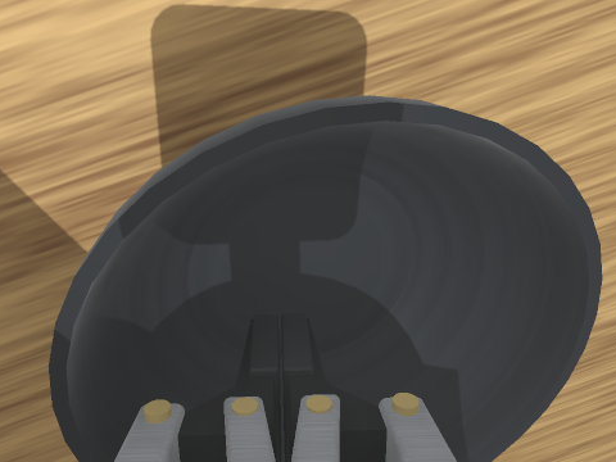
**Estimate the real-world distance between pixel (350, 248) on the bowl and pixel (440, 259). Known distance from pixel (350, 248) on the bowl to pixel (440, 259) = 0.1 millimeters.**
I think there's been a mix-up: it looks like 25 millimeters, not 0.1 millimeters.

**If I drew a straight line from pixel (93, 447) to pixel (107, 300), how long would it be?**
30 millimeters

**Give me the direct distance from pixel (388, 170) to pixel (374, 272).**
33 millimeters

